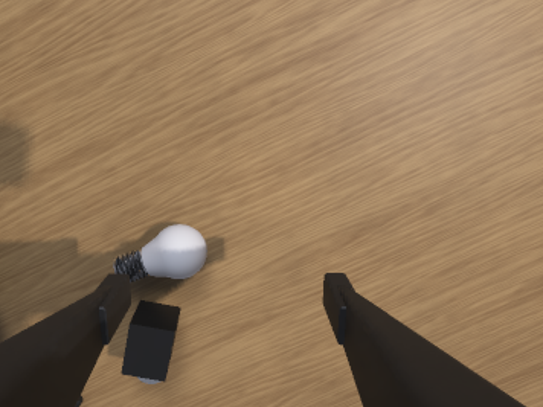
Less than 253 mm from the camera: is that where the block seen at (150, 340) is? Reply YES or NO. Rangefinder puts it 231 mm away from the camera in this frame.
YES
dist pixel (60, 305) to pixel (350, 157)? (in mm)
A straight line from pixel (60, 305) to pixel (350, 157) would be 196 mm long.
